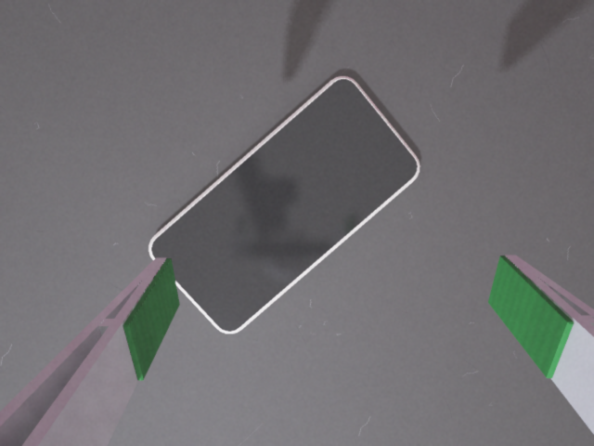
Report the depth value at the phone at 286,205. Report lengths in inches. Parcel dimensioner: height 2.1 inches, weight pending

8.1 inches

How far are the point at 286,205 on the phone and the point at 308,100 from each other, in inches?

2.4 inches

